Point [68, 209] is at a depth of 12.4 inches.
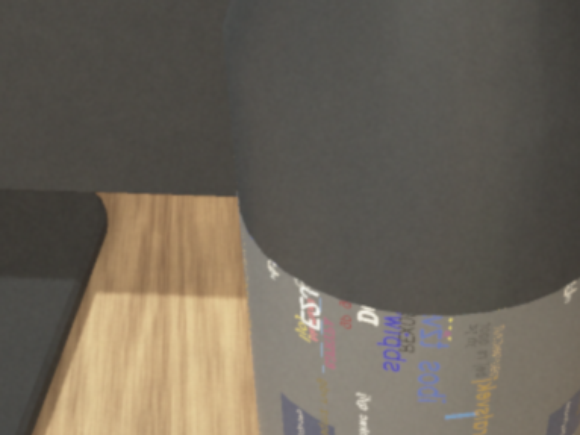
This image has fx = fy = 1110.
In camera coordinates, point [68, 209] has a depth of 12.4 inches.
